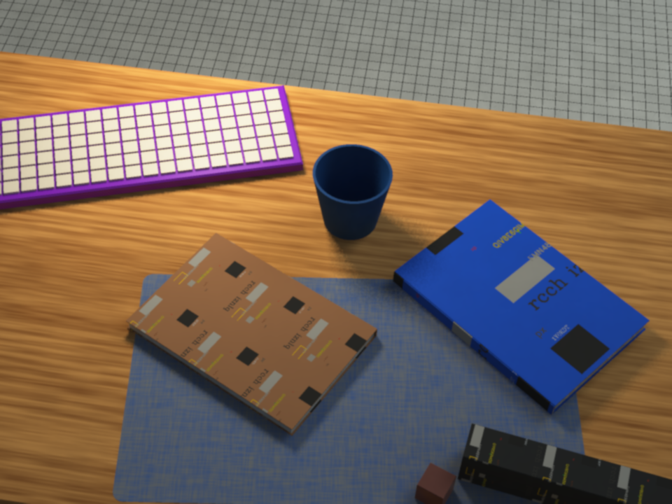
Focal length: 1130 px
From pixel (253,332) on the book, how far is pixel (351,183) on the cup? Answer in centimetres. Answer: ~21.5 centimetres
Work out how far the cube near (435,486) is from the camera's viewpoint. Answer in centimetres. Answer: ~101.9 centimetres
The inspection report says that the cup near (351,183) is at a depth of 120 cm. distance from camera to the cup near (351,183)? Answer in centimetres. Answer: 120 centimetres
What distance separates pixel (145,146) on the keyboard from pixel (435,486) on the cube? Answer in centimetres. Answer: ~50.2 centimetres
